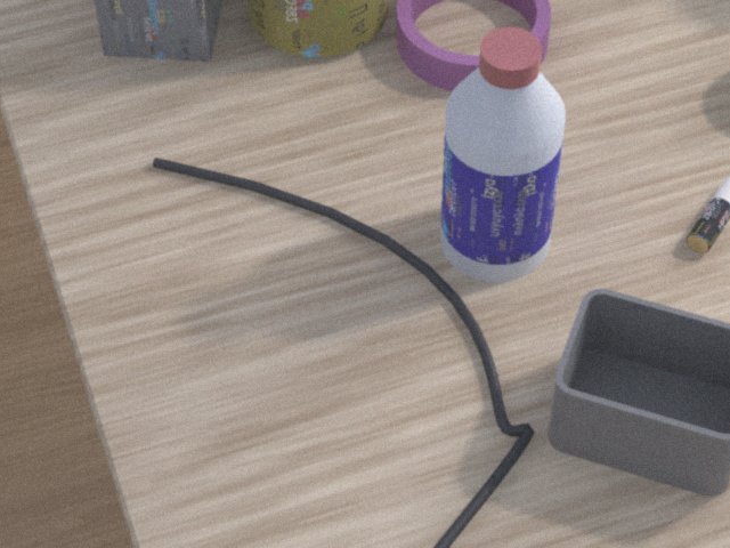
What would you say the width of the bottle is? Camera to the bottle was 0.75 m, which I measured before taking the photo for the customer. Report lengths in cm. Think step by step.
Distance from the camera ~ 75.0 cm, as given
Edges: (444, 150), (560, 158)
Size in the image = sqrt((560 - 444)**2 + (158 - 150)**2) = 116 px
Focal length ~ 1690 px
True size = distance from the camera * size in the image / focal length = 75.0 * 116 / 1690 = 5.1 cm
